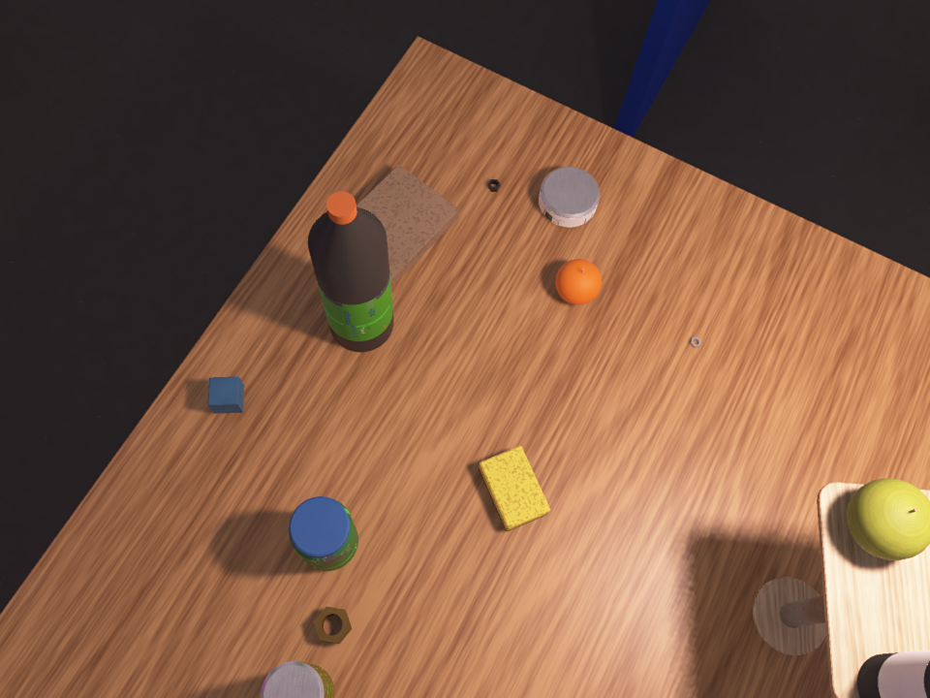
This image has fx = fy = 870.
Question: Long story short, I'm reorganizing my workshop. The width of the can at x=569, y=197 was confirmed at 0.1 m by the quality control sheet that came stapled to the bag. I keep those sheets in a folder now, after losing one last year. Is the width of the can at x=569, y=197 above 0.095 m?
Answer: yes

